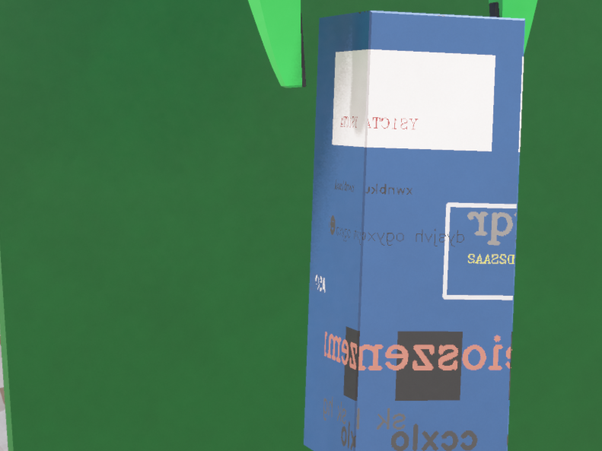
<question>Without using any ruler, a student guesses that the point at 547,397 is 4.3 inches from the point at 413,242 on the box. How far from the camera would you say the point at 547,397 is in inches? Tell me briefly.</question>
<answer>It's about 47.5 inches away.</answer>
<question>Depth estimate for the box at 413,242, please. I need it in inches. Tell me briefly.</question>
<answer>Somewhere near 31.6 inches.</answer>
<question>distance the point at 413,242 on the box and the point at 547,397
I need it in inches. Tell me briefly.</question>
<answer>My estimate is 16.9 inches.</answer>
